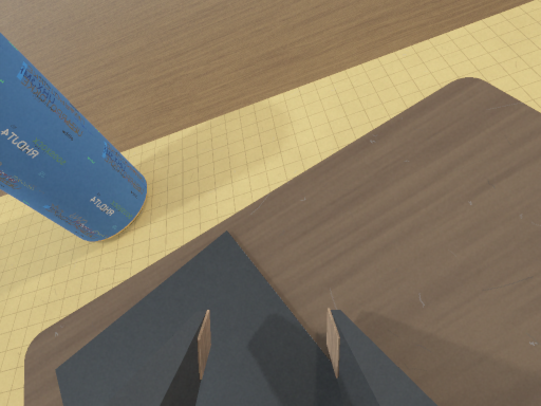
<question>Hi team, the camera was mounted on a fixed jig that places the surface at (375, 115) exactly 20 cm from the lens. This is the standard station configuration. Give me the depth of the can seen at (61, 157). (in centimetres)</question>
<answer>16.4 cm</answer>
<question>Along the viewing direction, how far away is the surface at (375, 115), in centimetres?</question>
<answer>20 cm</answer>
